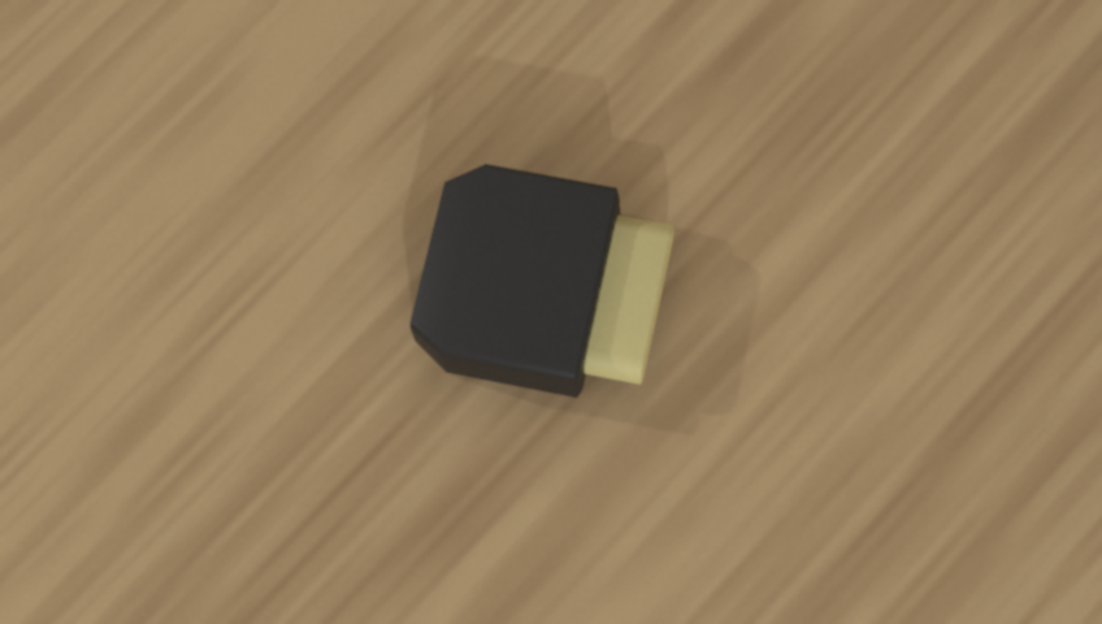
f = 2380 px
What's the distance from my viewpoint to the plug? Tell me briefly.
Roughly 0.379 m.
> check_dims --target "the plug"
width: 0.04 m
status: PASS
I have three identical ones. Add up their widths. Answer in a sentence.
It works out to 0.12 m.
